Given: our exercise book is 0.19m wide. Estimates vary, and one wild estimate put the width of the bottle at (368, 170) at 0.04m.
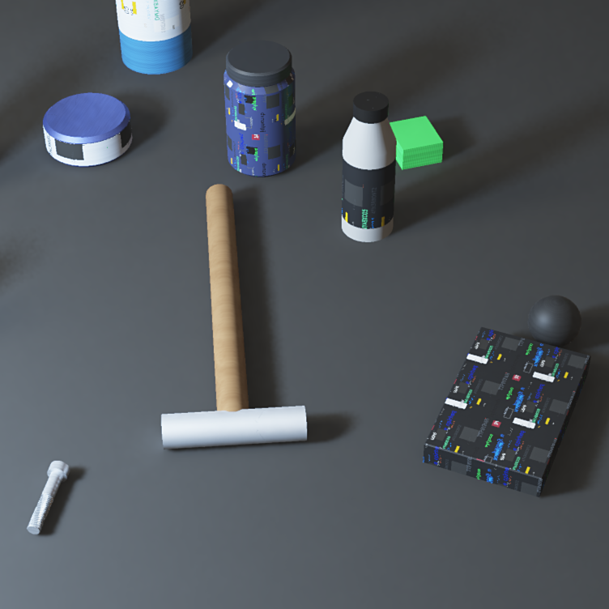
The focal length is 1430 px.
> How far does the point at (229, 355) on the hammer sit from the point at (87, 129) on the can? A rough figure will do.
0.34m
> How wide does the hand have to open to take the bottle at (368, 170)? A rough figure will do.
0.05m
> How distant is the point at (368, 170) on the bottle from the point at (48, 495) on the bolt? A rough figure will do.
0.4m
